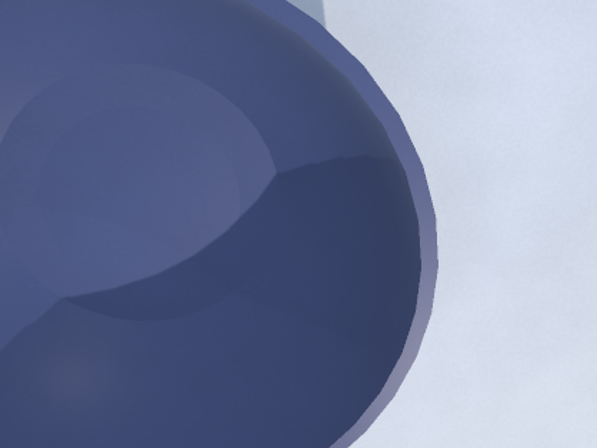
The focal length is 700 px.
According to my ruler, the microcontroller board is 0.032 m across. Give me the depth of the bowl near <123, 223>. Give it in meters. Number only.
0.154

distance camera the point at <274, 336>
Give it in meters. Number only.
0.158

